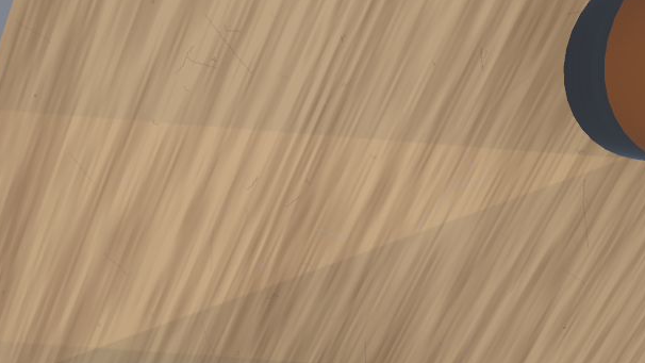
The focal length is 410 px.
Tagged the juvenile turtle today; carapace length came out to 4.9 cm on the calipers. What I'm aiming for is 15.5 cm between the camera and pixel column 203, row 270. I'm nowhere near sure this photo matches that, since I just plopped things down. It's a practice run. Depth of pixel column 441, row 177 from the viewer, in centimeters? 11.2 cm.
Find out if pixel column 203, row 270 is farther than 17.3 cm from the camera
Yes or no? No.
